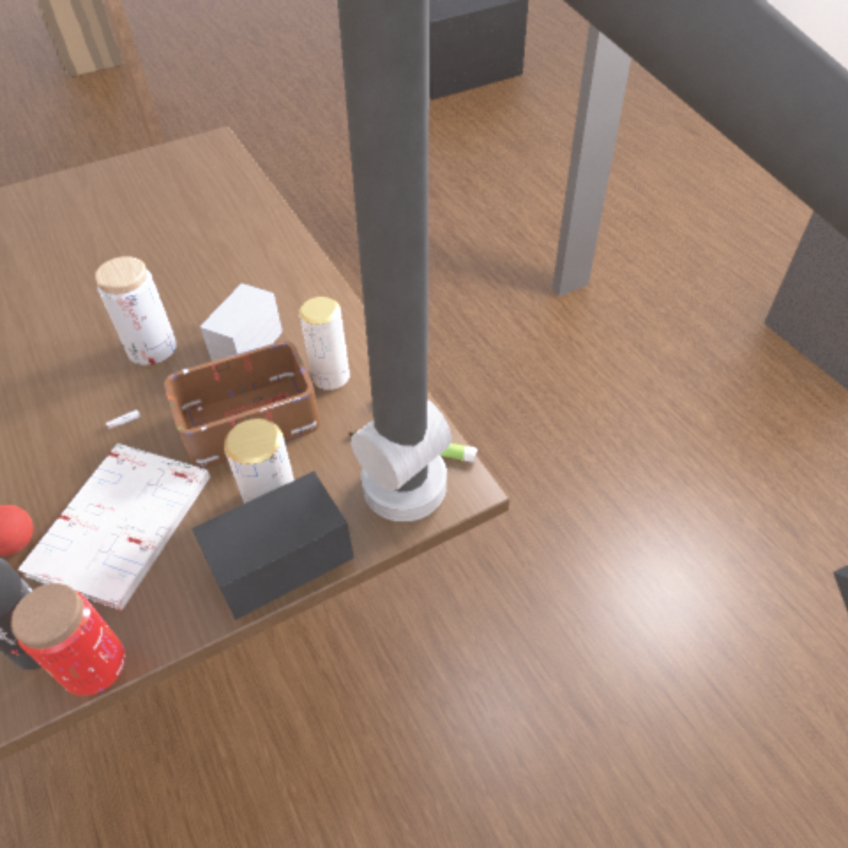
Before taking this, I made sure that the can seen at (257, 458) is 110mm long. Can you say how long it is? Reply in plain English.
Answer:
Along its longest axis, the can seen at (257, 458) measures 110mm.
